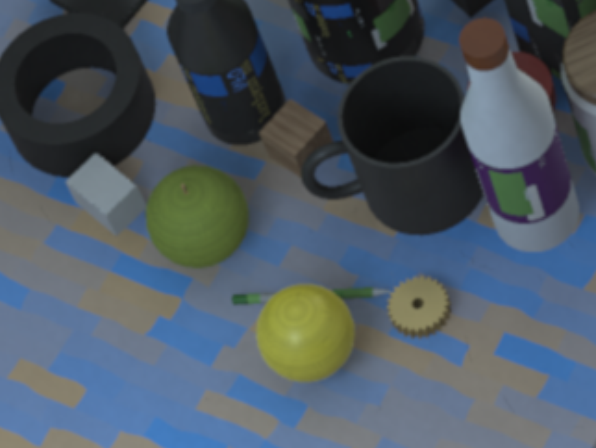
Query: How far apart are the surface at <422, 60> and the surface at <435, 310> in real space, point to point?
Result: 0.17 m
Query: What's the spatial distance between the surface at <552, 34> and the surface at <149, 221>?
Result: 0.31 m
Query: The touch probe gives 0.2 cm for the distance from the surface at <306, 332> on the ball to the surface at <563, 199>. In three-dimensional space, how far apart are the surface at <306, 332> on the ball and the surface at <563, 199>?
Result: Roughly 0.2 m. The 0.2 cm figure must have the wrong number or unit.
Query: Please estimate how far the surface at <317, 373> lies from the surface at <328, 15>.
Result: 0.25 m
